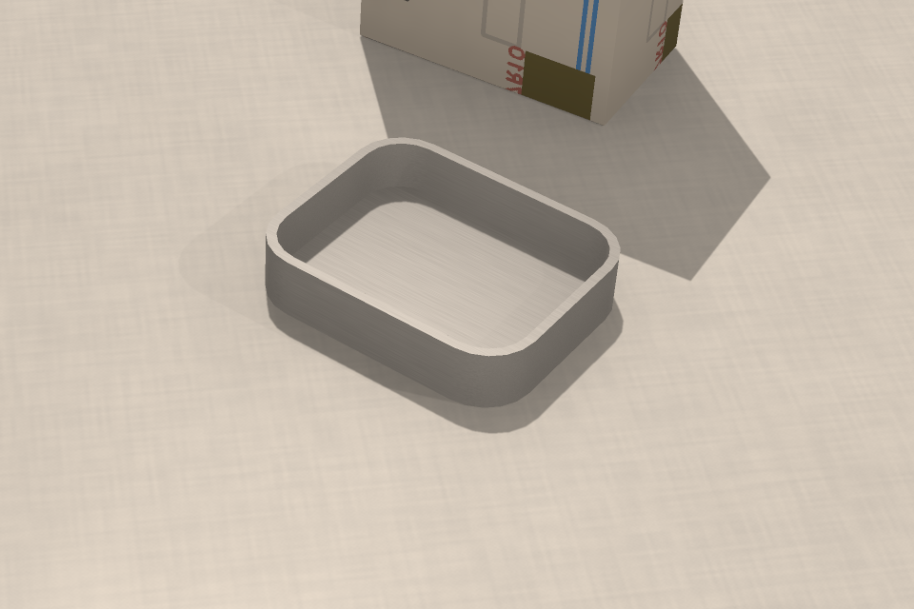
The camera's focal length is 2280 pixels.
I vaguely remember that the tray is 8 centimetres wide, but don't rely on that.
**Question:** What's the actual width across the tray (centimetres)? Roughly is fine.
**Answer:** 10 centimetres

